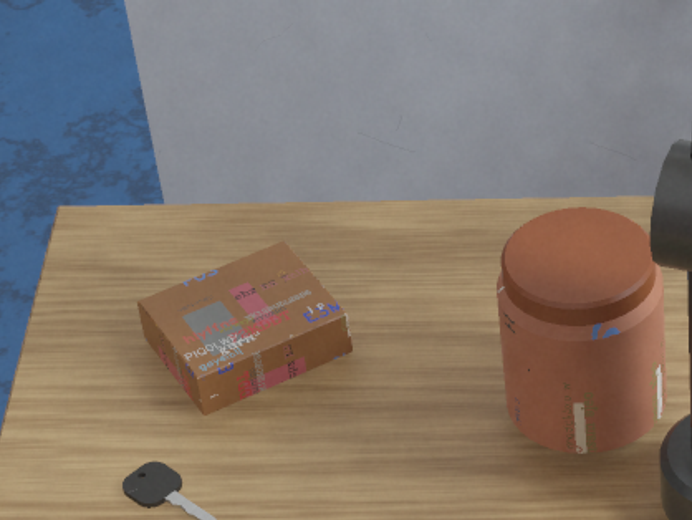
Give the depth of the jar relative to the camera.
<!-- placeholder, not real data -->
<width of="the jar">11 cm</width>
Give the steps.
Actual size ≈ 8.2 cm
Edge pixels: (500, 333), (664, 327)
Size in pixels = √((664 − 500)² + (333 − 327)²) = 164 px
Focal length ≈ 2670 px
Distance from the camera = focal length × actual size ÷ size in pixels = 2670 × 8.2 ÷ 164 = 133.5 cm
